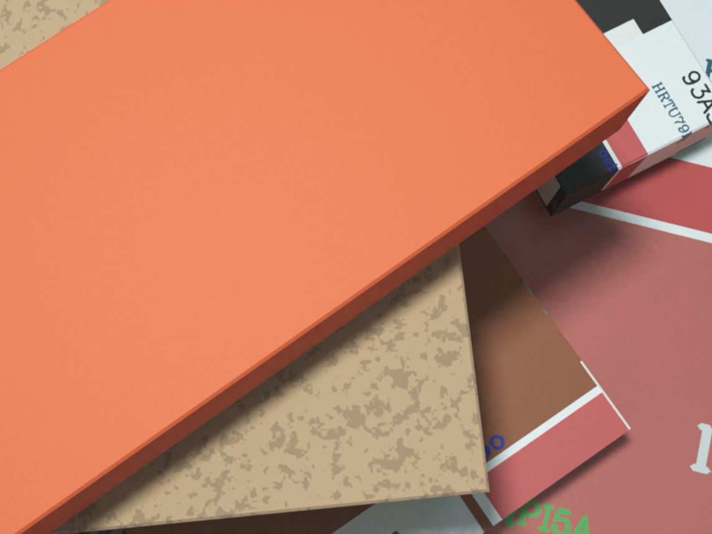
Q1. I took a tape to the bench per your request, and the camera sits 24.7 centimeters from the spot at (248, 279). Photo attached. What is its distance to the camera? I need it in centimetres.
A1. 24.7 centimeters.

